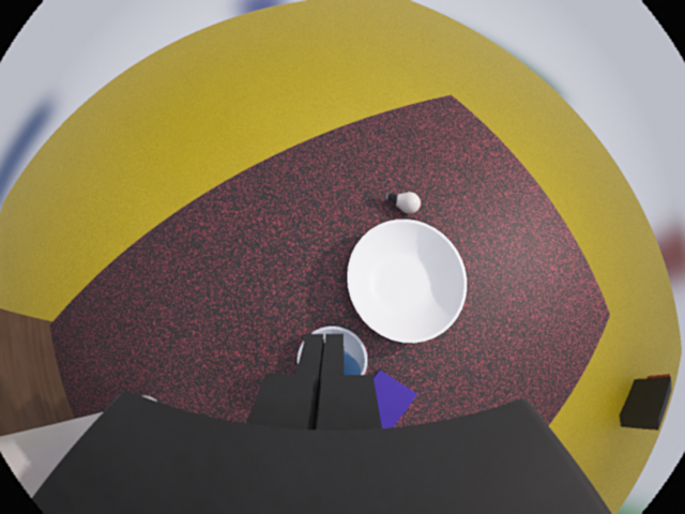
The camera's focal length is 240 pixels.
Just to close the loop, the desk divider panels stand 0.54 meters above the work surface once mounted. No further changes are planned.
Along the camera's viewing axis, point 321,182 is 0.38 meters out.
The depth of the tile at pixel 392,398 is 0.28 meters.
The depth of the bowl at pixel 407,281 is 0.33 meters.
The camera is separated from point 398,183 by 0.39 meters.
